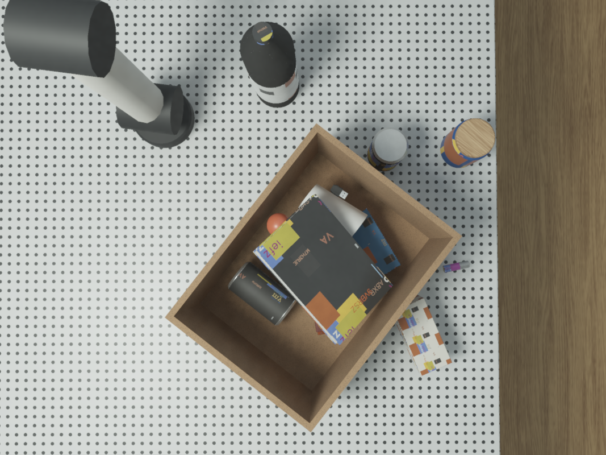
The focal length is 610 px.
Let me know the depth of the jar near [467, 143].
Roughly 106.4 cm

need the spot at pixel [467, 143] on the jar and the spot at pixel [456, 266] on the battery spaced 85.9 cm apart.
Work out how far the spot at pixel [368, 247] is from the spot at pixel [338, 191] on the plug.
Roughly 12.7 cm

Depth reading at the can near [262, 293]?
Roughly 113.7 cm

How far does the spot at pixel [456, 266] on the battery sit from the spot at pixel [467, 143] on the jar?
Roughly 25.4 cm

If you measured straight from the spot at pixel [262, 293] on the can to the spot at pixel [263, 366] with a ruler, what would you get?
Roughly 13.4 cm

